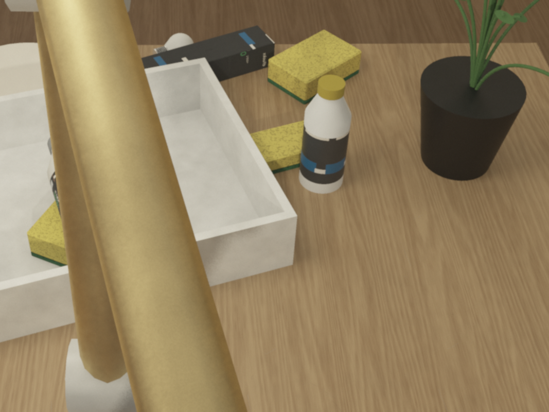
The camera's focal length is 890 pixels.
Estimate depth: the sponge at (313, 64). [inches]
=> 46.6
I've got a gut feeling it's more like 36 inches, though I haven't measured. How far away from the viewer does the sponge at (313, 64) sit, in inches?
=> 46.6
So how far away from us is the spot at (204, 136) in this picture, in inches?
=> 44.1
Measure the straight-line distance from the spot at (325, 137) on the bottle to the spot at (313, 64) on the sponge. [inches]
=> 8.5
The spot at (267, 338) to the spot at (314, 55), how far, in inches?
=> 17.9
